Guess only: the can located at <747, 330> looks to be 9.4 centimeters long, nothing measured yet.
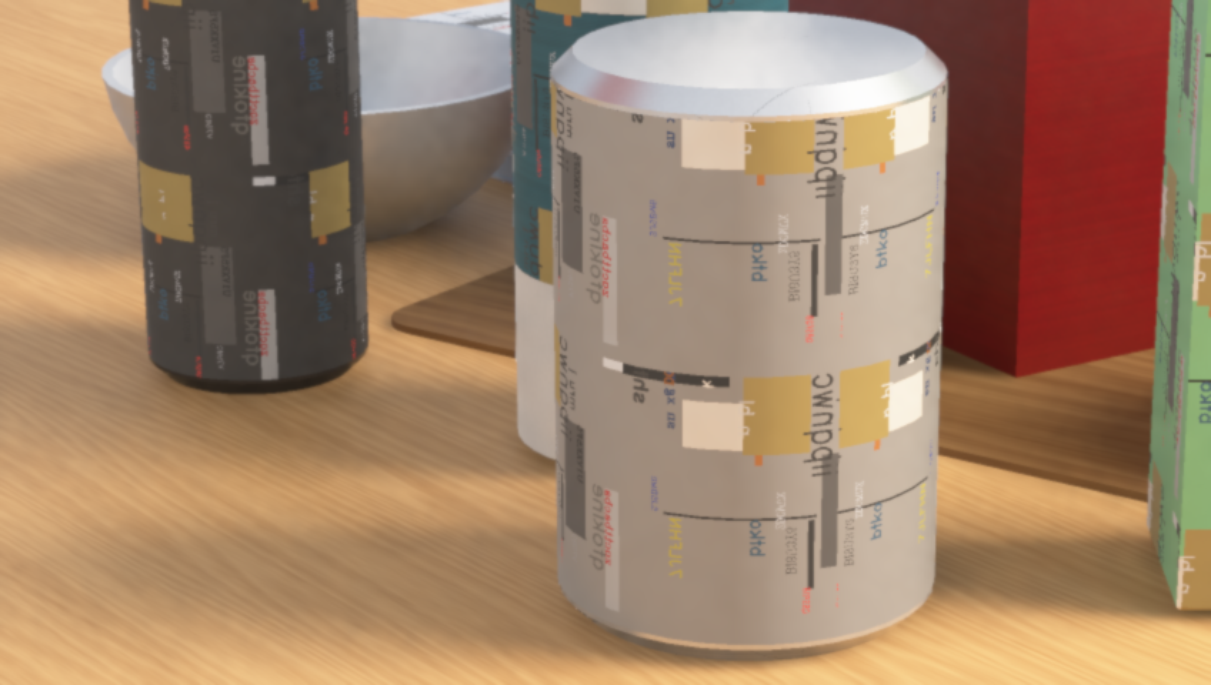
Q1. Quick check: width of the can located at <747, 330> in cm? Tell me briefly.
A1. My estimate is 7.2 centimetres.

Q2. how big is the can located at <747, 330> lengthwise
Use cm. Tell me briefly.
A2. Roughly 12.6 centimetres.

